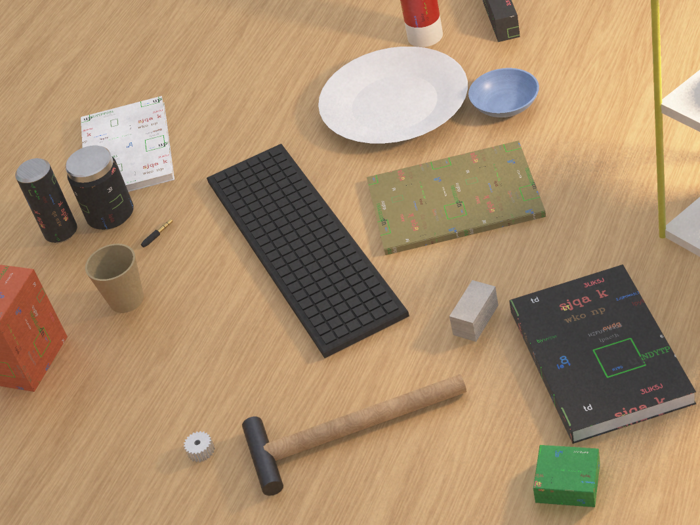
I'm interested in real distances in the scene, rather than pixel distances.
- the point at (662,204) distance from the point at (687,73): 37 cm
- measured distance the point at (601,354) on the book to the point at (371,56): 75 cm
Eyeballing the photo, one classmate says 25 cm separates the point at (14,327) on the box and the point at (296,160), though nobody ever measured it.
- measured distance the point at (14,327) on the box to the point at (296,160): 54 cm
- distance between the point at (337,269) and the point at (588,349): 39 cm
